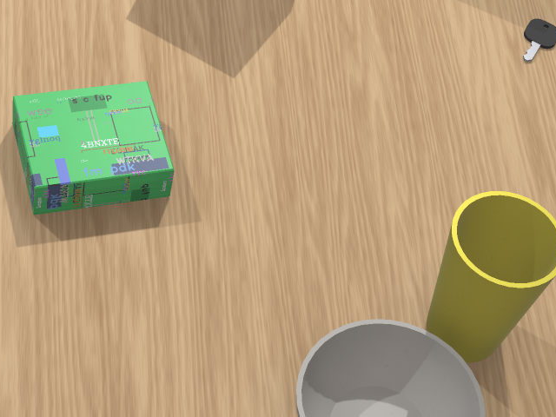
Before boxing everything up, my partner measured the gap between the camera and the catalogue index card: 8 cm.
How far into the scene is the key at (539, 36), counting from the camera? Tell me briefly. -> Somewhere near 105 cm.
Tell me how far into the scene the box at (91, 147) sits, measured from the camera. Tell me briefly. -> Estimated at 89 cm.
